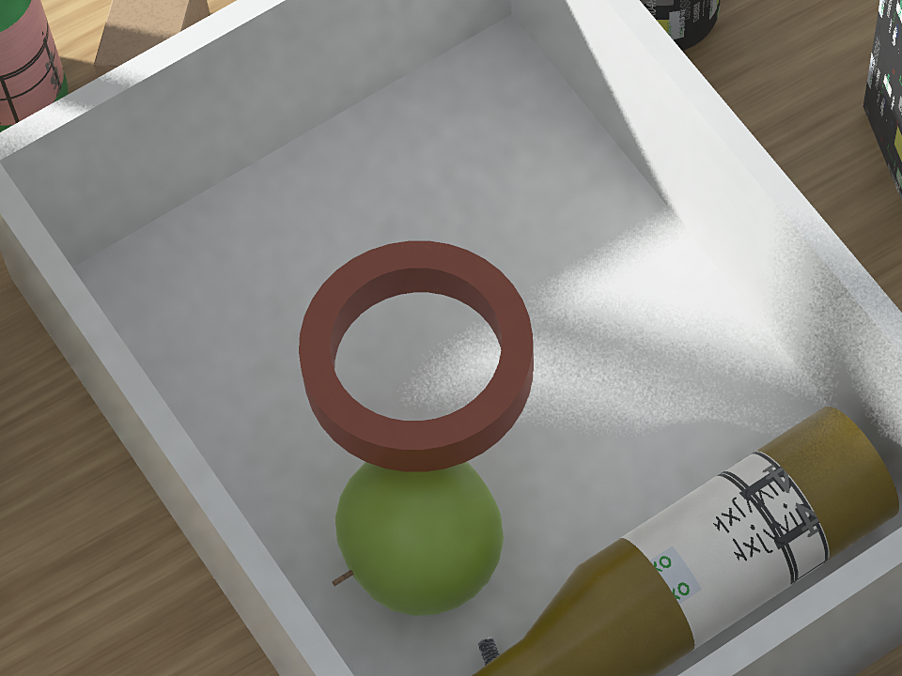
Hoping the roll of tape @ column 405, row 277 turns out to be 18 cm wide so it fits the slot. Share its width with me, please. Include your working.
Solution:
Distance from the camera ≈ 120.2 cm
Opposite edges: (300, 356), (533, 356)
Span in pixels = 533 − 300 = 233 px
Focal length ≈ 2720 px
Actual span = distance from the camera × span in pixels ÷ focal length = 120.2 × 233 ÷ 2720 = 10.3 cm
